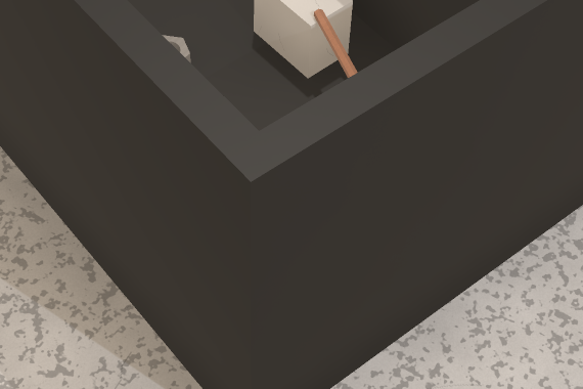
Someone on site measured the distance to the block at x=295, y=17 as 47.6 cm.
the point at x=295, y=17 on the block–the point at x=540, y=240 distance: 13.1 cm.
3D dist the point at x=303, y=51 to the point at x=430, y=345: 13.6 cm.
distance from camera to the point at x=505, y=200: 40.2 cm.
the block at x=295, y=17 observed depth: 47.6 cm.
